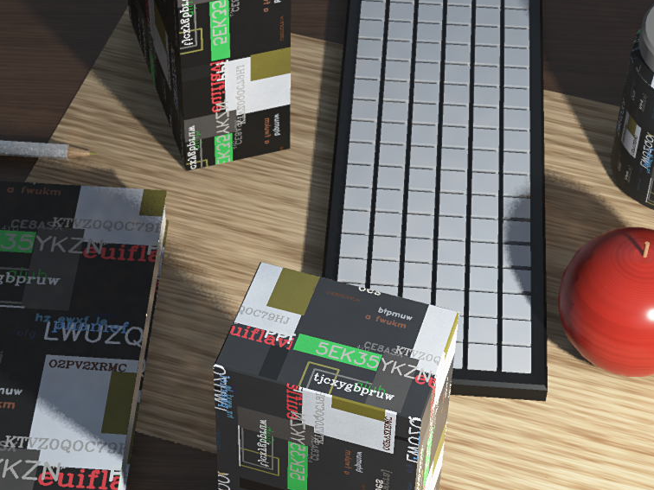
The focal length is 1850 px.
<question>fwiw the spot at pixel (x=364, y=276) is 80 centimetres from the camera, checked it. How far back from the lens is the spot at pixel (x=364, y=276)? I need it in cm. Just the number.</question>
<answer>80</answer>
